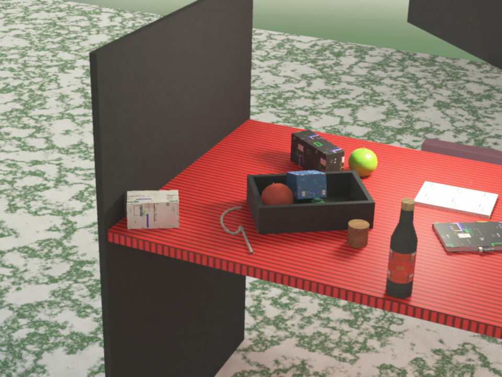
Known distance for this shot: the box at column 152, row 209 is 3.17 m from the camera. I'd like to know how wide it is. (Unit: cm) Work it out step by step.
Depth = 317.0 cm (given)
Edge pixels: (127, 210), (178, 208)
Apparent size = √((178 - 127)² + (210 - 208)²) = 51 px
Focal length ≈ 950 px
Actual size = depth · apparent size / focal length = 317.0 · 51 / 950 = 17.0 cm
